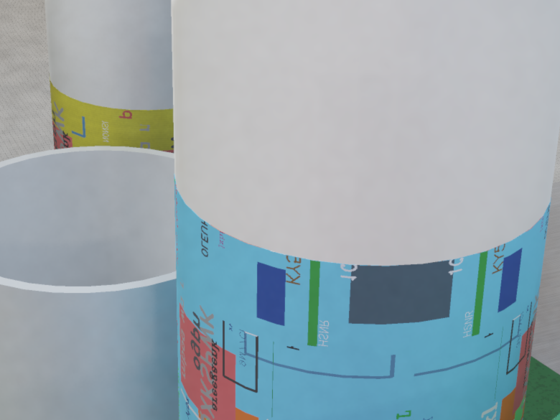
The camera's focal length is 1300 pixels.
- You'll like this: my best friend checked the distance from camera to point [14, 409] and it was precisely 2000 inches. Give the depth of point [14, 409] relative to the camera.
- Roughly 13.2 inches. The 2000 inches figure must have the wrong number or unit.
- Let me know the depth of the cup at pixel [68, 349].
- 12.5 inches
